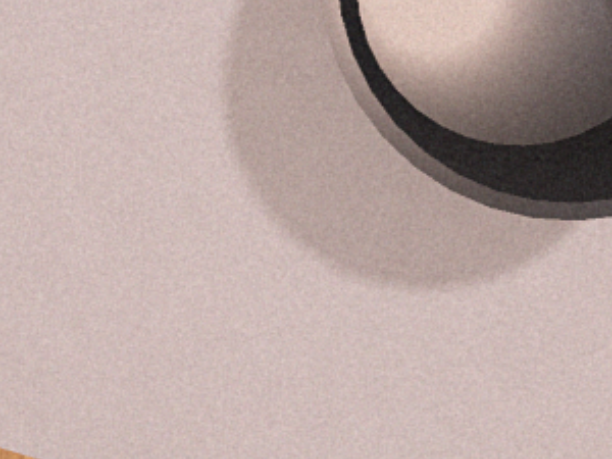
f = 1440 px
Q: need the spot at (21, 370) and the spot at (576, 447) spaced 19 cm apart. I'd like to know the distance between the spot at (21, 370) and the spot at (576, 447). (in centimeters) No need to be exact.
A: 14 cm
